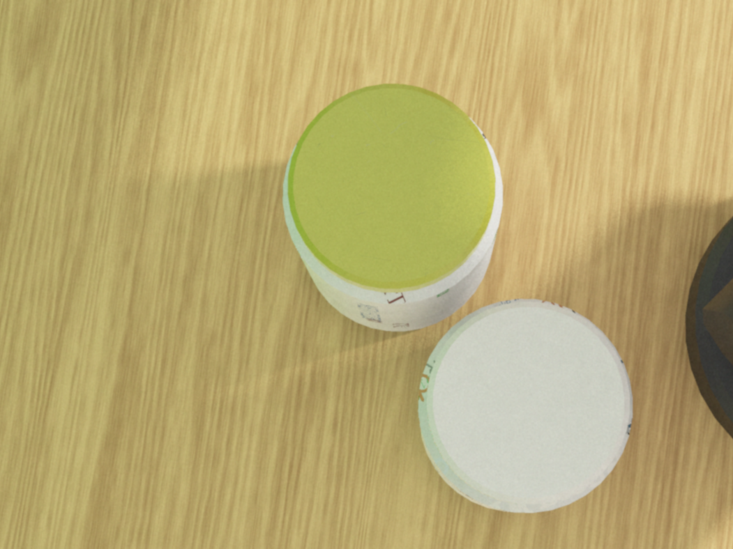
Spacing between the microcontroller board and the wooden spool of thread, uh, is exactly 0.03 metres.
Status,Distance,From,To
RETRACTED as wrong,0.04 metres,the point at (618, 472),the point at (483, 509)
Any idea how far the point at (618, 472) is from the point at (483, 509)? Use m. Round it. Roughly 0.05 metres in a straight line.
